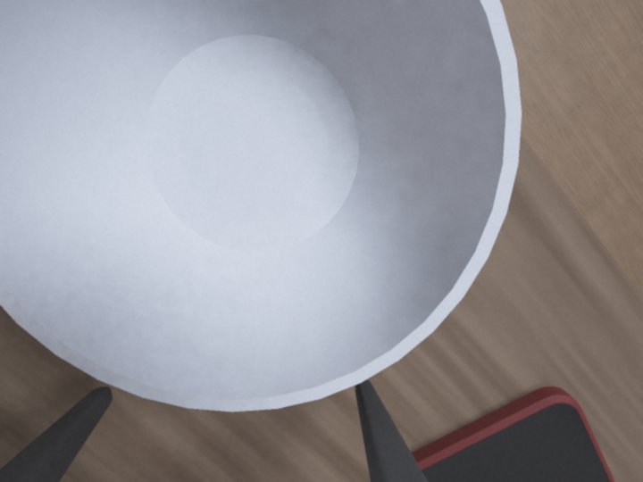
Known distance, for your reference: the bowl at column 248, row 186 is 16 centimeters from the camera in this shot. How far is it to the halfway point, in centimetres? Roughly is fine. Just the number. 8
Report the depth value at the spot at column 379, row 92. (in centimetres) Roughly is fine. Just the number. 15
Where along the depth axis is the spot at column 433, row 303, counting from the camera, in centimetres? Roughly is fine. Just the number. 12
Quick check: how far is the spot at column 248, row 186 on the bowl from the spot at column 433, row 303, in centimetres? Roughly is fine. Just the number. 8
